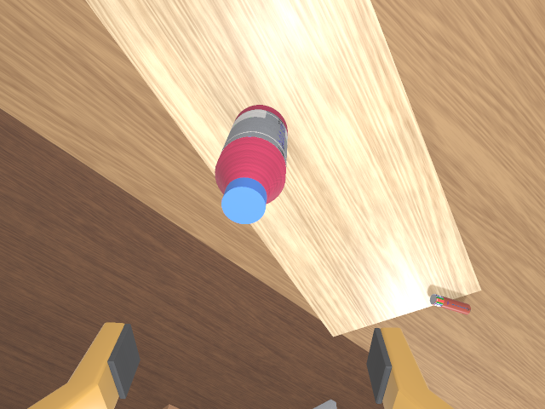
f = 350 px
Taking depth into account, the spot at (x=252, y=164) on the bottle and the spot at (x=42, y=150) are 1.48 m apart.
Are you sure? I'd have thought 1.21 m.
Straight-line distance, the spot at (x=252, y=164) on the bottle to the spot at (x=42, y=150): 1.48 m.
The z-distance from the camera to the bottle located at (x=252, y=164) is 0.25 m.
